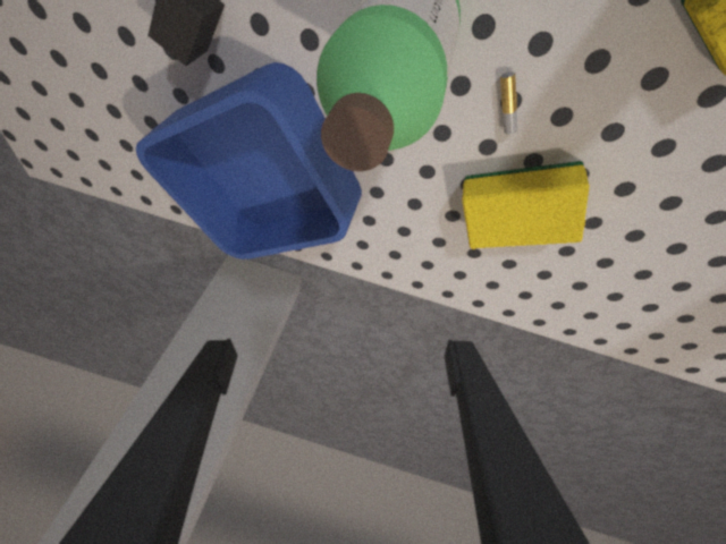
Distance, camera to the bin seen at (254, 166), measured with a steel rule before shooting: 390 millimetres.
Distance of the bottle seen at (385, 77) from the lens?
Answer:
162 millimetres
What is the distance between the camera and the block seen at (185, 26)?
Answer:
267 millimetres
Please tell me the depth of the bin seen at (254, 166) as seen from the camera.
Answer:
390 millimetres
